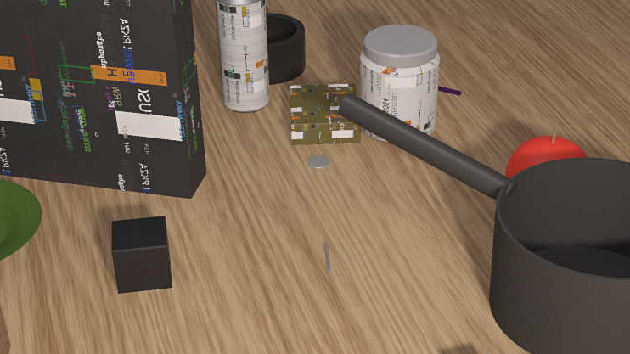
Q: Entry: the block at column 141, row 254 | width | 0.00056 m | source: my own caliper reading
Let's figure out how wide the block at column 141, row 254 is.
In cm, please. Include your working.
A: 0.00056 m can't be right, so I'll go by the picture.
Distance ≈ 88.0 cm
Opposite edges: (112, 257), (169, 251)
Apparent size = √((169 - 112)² + (257 - 251)²) = 57 px
Focal length ≈ 1040 px
Physical size = distance · apparent size / focal length = 88.0 · 57 / 1040 = 4.8 cm
